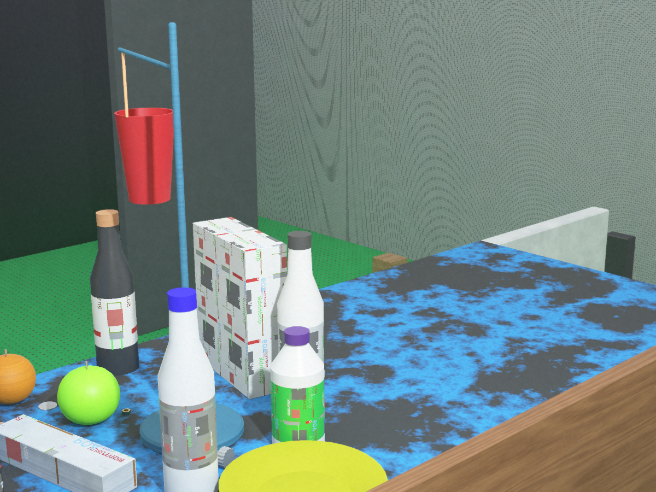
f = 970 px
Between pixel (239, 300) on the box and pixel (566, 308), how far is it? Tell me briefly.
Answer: Roughly 627 mm.
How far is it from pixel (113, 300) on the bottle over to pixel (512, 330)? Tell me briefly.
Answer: approx 621 mm
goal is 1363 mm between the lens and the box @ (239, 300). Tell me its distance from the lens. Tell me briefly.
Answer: Roughly 1275 mm from the viewpoint.
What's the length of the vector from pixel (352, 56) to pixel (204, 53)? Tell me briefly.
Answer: About 1195 mm apart.
